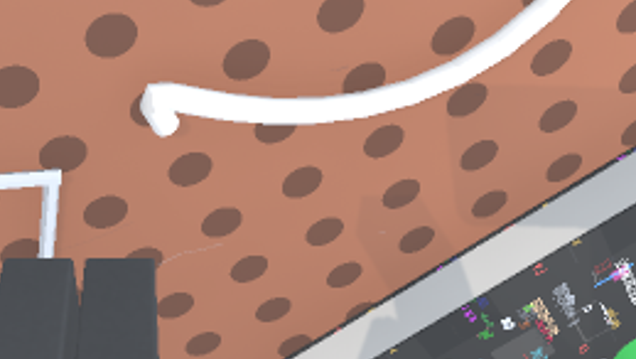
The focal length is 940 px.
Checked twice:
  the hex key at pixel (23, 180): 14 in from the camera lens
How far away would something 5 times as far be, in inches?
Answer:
70 in
